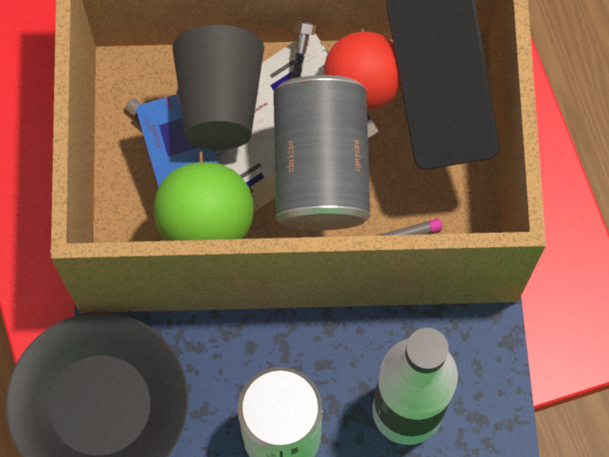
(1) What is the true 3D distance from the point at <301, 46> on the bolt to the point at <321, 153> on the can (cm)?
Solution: 16.4 cm
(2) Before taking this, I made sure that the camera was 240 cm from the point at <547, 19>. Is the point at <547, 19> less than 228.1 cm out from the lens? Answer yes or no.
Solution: no
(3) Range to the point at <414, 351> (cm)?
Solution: 128.2 cm
